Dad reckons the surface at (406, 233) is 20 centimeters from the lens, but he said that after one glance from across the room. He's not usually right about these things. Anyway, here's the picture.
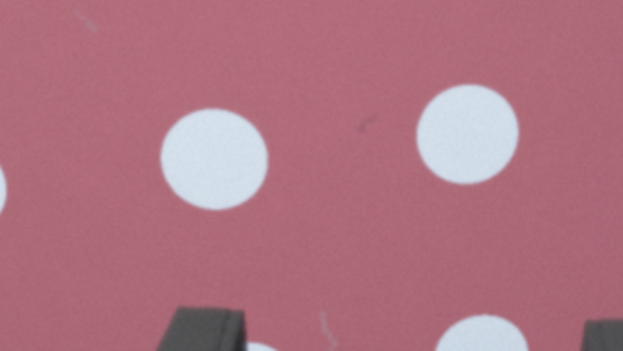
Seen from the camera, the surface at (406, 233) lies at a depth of 15 centimeters.
